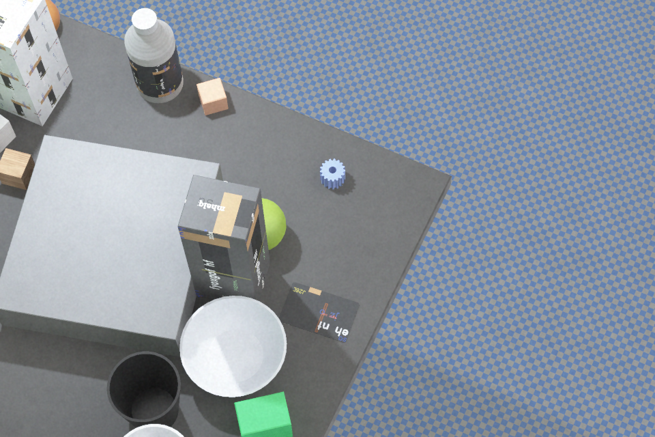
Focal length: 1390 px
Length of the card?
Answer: 0.09 m
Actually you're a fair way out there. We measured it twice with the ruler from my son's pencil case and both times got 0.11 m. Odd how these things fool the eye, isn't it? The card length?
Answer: 0.11 m
